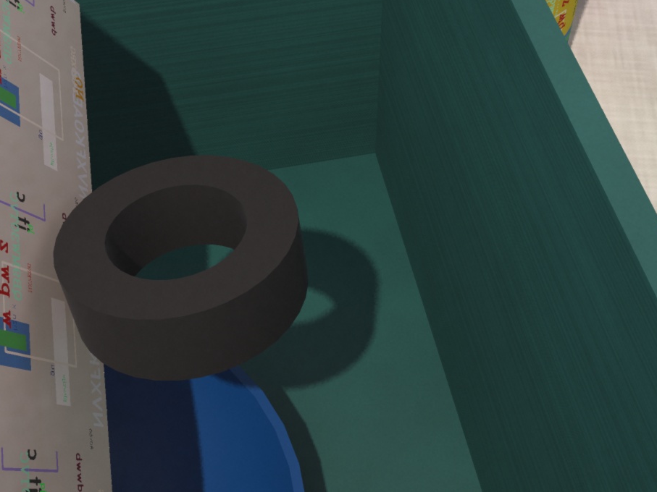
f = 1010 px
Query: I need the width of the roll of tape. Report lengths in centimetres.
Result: about 5.2 cm
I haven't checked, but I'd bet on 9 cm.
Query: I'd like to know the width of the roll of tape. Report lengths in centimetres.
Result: about 5.2 cm
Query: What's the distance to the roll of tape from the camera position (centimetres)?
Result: about 20.6 cm
